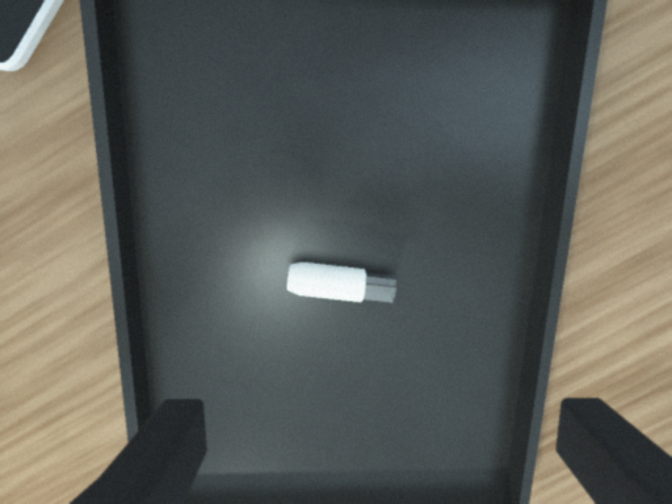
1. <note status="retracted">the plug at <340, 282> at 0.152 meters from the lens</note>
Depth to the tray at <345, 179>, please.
0.205 meters.
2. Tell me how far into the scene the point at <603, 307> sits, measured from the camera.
0.231 meters.
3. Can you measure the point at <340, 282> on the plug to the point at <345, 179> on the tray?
0.049 meters.
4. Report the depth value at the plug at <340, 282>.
0.204 meters.
